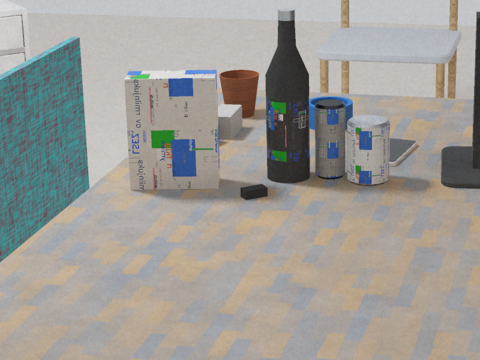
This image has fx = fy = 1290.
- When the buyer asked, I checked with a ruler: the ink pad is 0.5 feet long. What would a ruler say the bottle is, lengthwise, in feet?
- about 1 foot
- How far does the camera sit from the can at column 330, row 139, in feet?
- about 7.4 feet
